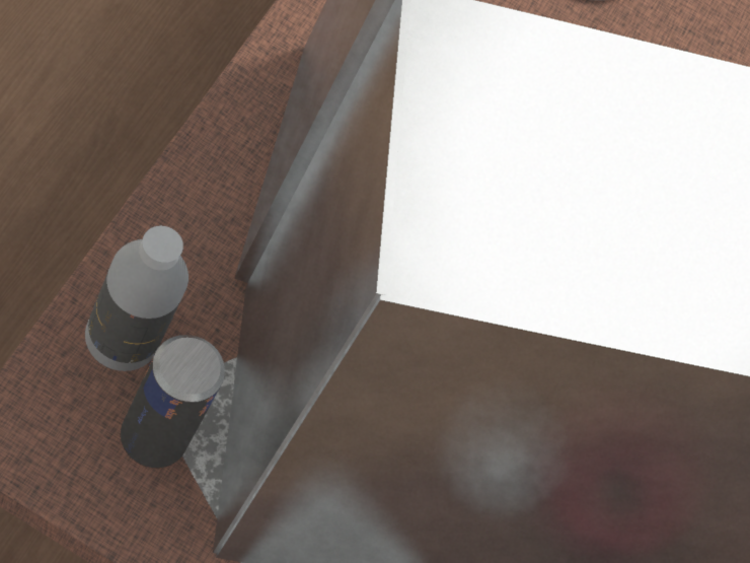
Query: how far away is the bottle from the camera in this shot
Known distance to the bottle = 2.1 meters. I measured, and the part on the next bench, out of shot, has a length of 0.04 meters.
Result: 2.1 meters
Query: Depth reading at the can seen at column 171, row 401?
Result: 2.05 meters
